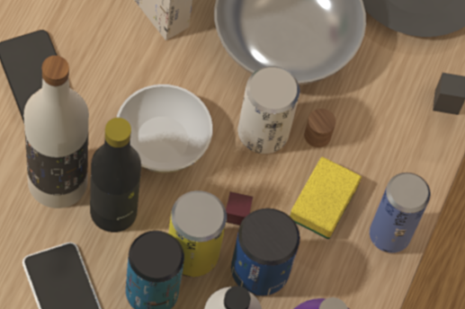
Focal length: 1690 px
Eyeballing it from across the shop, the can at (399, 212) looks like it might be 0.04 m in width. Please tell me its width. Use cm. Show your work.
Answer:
Distance from the camera ≈ 202.3 cm
Edge pixels: (379, 203), (419, 221)
Size in pixels = √((419 - 379)² + (221 - 203)²) = 44 px
Real size = distance from the camera × size in pixels / focal length = 202.3 × 44 / 1690 = 5.3 cm
